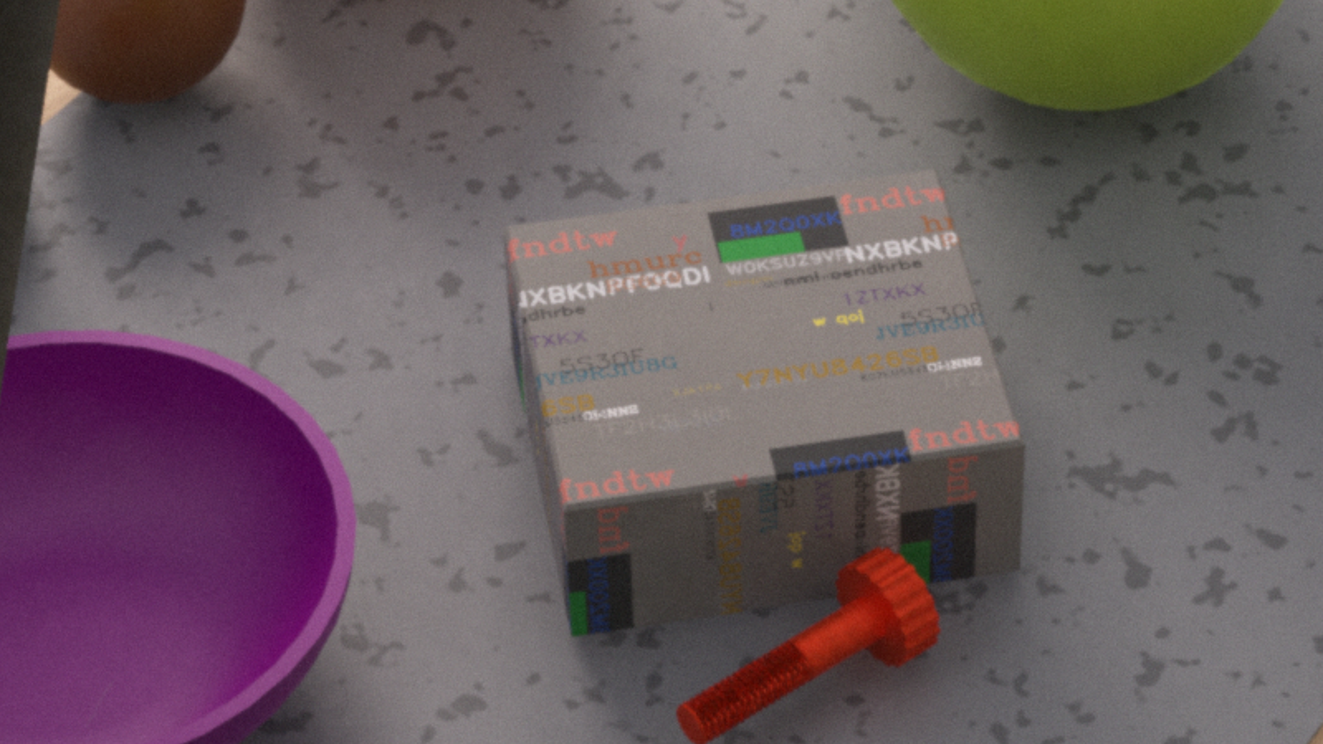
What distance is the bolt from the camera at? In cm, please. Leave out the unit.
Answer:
77.2
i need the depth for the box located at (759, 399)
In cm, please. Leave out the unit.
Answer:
78.2
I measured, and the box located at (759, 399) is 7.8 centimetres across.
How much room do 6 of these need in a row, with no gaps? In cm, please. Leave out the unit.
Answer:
46.8
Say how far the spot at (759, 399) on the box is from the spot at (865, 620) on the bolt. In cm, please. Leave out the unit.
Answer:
4.1
